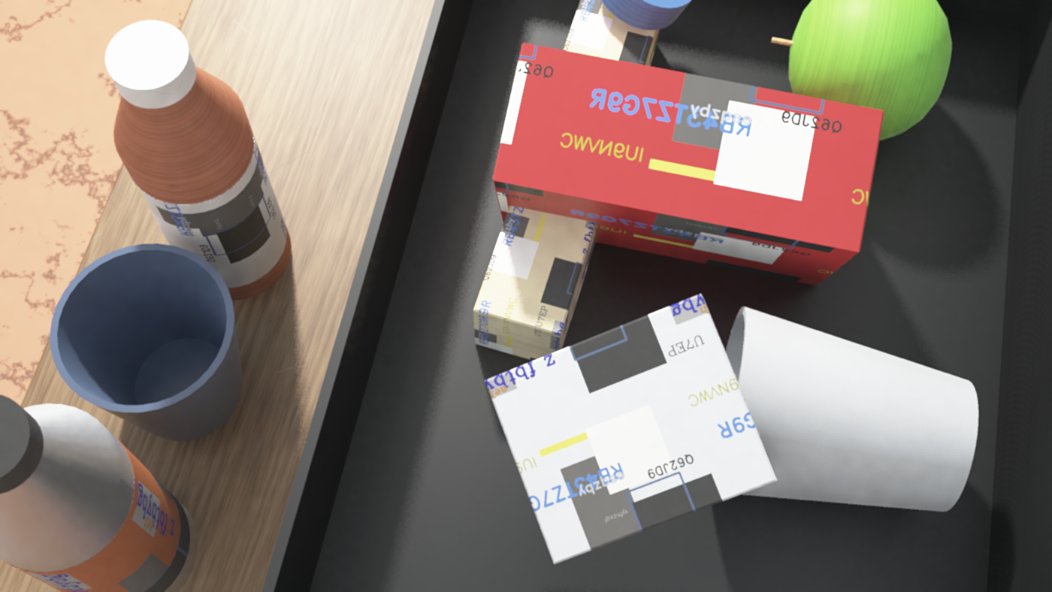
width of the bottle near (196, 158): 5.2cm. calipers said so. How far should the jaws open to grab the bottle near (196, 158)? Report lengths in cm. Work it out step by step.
Real size = 5.2 cm (given)
No estimate is needed, so the answer is 5.2 cm.
